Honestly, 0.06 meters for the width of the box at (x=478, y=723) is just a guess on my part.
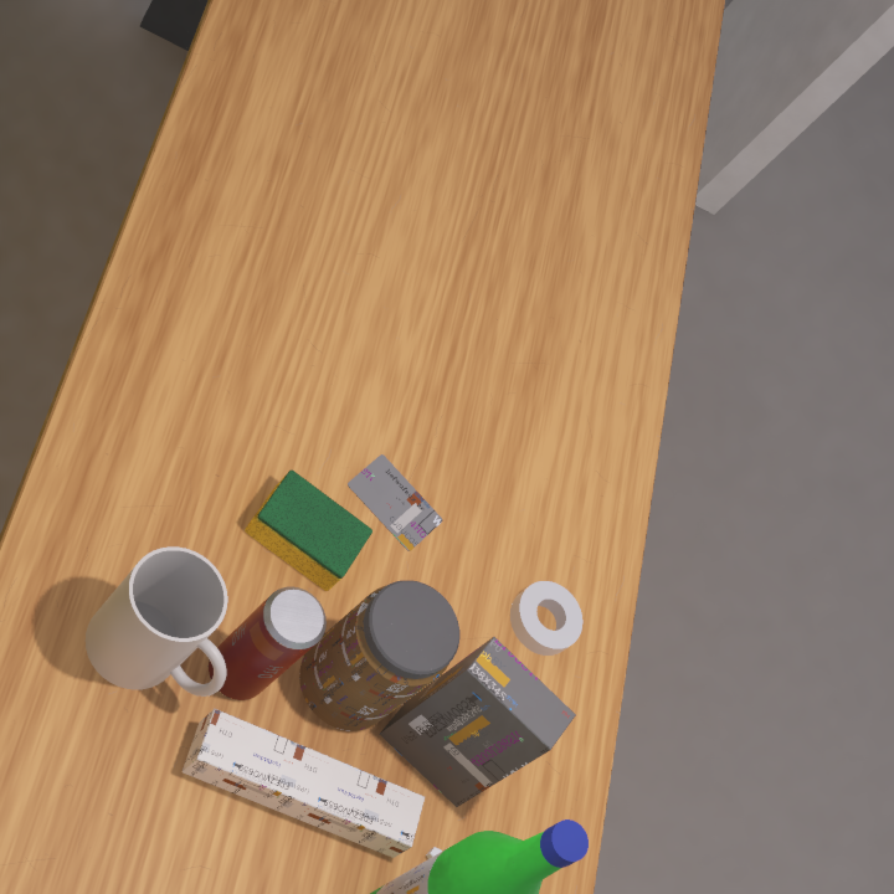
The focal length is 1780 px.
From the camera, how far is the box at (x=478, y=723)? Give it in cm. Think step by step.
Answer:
Real span ~ 10.2 cm
Endpoints: (432, 681), (521, 766)
Span in the image = sqrt((521 - 432)**2 + (766 - 681)**2) = 123 px
Distance from the camera = focal length * real span / span in the image = 1780 * 10.2 / 123 = 147.6 cm
